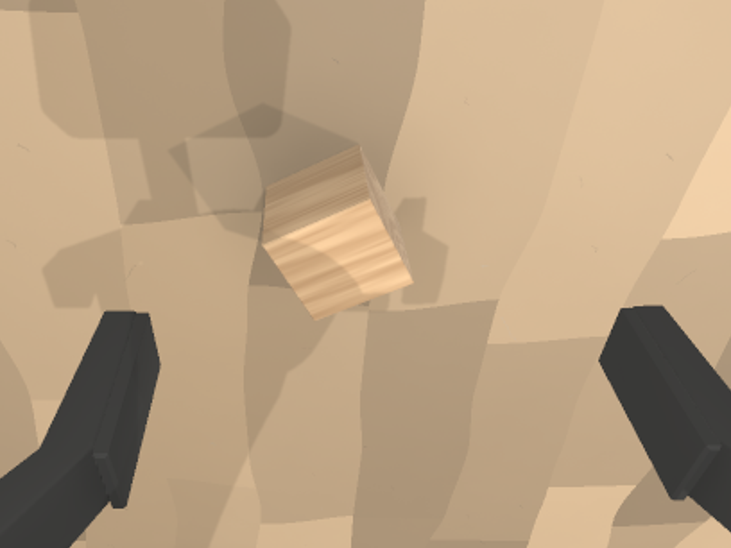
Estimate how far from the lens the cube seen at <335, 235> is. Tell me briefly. Approximately 183 mm.
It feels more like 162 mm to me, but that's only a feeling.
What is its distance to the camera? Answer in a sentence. I'd estimate 183 mm.
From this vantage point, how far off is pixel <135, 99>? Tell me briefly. Close to 186 mm.
